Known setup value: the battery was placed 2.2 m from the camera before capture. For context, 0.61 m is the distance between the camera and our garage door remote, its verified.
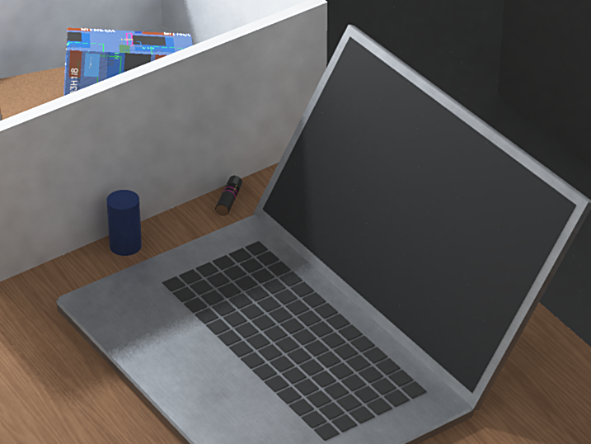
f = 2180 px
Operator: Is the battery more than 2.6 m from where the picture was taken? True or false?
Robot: False.
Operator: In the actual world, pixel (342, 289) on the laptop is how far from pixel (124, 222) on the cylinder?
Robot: Around 0.22 m.
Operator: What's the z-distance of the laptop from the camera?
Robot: Around 2.08 m.
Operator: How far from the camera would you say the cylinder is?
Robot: Around 2.13 m.
